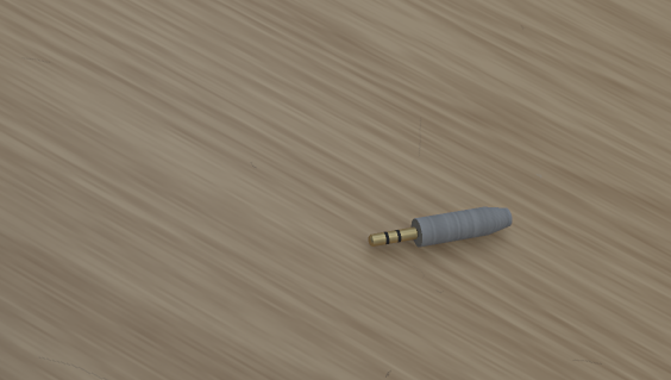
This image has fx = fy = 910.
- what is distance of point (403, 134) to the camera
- Approximately 27.6 cm.
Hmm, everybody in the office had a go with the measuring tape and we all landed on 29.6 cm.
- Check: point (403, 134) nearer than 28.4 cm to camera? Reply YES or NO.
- NO.
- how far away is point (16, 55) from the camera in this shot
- Approximately 28.5 cm.
